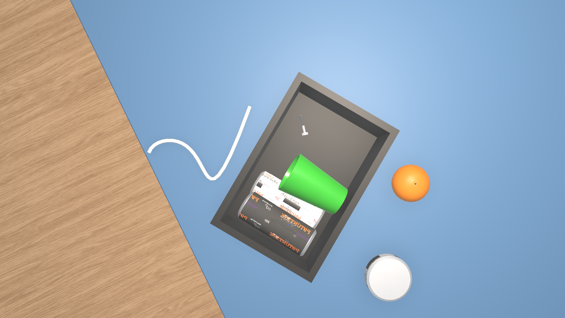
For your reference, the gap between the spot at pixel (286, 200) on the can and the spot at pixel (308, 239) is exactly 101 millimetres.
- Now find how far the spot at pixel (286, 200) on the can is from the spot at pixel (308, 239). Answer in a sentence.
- The segment joining the spot at pixel (286, 200) on the can and the spot at pixel (308, 239) has a length of 101 millimetres.
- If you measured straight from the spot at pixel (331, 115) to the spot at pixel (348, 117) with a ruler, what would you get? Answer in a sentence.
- Going straight from the spot at pixel (331, 115) to the spot at pixel (348, 117) covers 59 millimetres.
